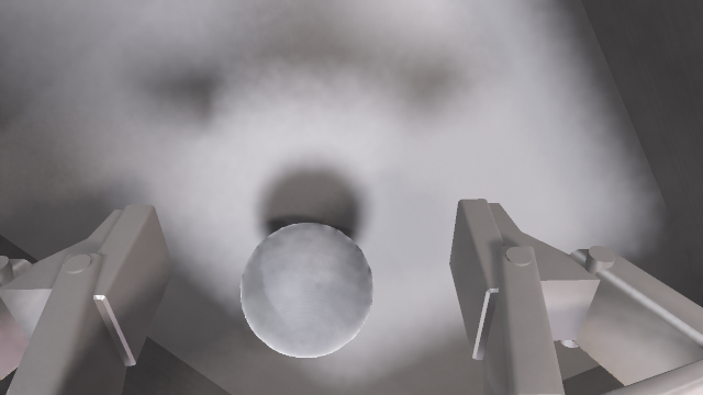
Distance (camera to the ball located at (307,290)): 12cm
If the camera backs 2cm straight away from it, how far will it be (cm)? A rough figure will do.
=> 14cm
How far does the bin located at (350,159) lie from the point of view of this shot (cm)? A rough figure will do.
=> 14cm
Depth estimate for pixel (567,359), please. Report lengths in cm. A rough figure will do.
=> 19cm
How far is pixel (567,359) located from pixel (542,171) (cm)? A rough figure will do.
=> 9cm
